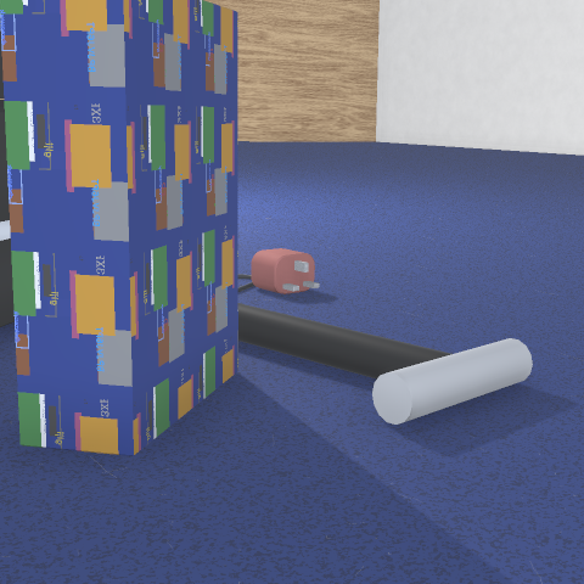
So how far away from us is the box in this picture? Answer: 403 mm
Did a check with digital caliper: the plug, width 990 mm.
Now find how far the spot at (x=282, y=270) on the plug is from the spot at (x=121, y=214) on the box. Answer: 397 mm
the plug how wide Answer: I think there's been a mix-up: it looks like 37 mm, not 990 mm.
